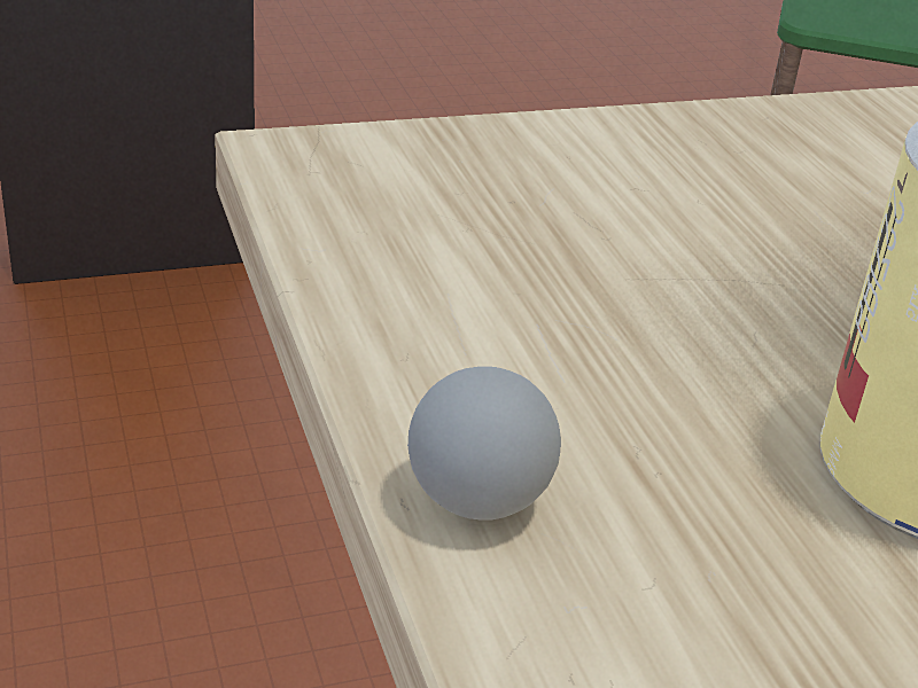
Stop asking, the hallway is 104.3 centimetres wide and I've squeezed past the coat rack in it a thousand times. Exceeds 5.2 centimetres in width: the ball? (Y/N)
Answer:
N.
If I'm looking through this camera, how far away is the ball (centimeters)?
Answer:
35.7
